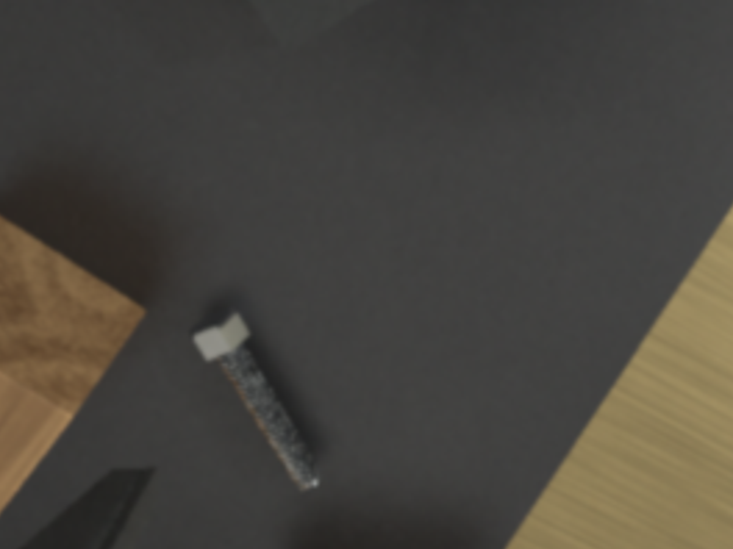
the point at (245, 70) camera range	24 centimetres
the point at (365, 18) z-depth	23 centimetres
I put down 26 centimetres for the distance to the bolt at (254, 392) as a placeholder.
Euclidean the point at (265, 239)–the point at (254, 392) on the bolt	4 centimetres
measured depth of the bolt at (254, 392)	27 centimetres
